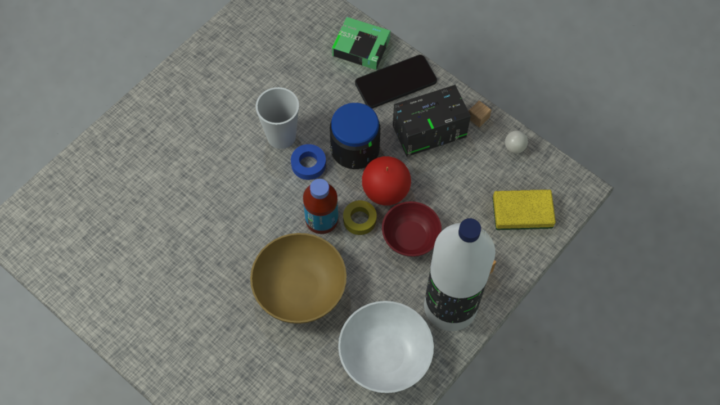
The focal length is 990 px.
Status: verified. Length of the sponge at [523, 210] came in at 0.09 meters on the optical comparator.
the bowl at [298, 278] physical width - 0.14 meters.
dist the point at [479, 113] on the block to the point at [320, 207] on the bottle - 0.32 meters.
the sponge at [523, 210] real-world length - 0.09 meters.
